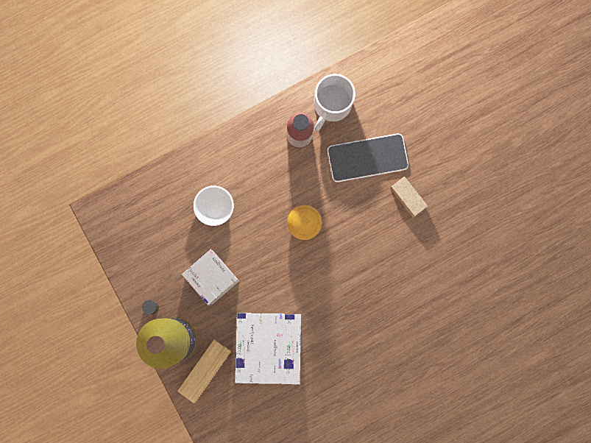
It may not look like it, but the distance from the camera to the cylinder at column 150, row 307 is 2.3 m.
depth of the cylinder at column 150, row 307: 2.3 m
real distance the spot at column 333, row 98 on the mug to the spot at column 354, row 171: 0.2 m
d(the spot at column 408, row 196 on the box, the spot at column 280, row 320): 0.4 m
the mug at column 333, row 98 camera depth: 2.4 m
